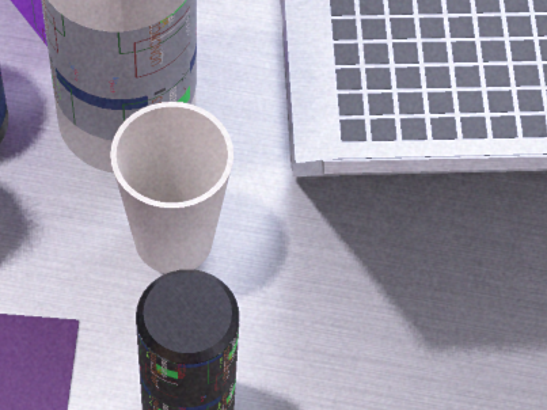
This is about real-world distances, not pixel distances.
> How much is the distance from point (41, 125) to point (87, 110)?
The distance is about 8.1 centimeters.
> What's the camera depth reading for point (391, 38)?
It's about 108.1 centimeters away.
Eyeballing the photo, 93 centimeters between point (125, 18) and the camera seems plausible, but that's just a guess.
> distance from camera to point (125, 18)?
About 89.3 centimeters from the camera.
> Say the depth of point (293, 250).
About 101.8 centimeters from the camera.
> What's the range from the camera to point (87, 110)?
Approximately 98.1 centimeters.
